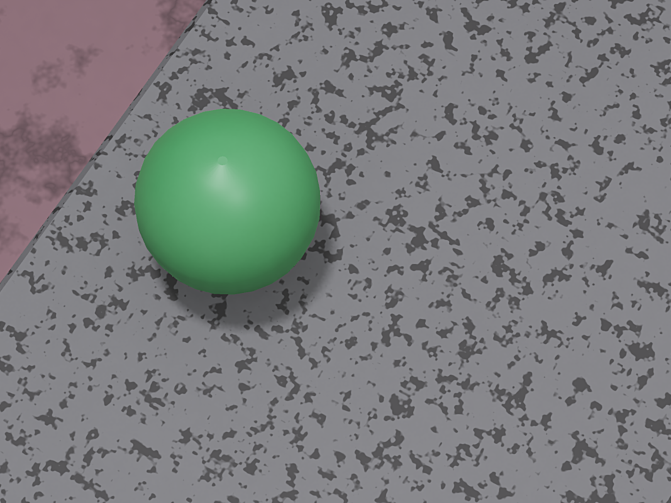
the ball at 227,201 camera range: 48 centimetres
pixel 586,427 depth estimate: 50 centimetres
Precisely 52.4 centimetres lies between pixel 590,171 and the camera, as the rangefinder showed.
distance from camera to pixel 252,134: 48.7 centimetres
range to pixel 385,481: 49.5 centimetres
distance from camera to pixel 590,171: 52.4 centimetres
